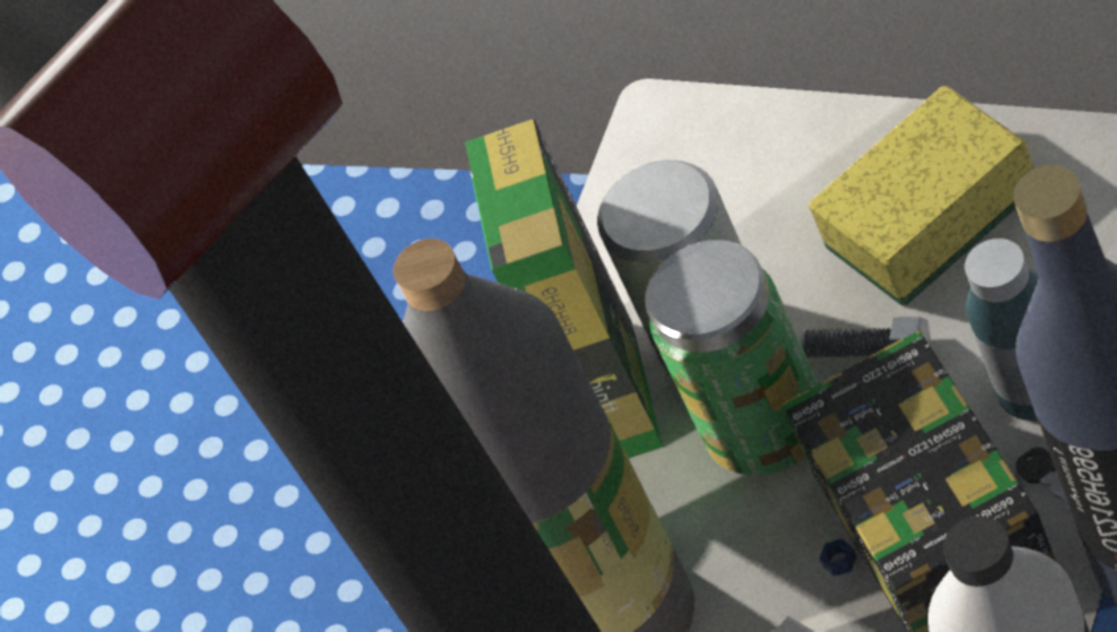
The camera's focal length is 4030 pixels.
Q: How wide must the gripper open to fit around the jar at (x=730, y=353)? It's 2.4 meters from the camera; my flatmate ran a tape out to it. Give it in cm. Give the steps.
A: Distance from the camera = 240.0 cm (your figure)
Opposite edges: (675, 384), (795, 331)
Span in the image = sqrt((795 - 675)^2 + (384 - 331)^2) = 131 px
Actual span = distance from the camera * span in the image / focal length = 240.0 * 131 / 4030 = 7.8 cm
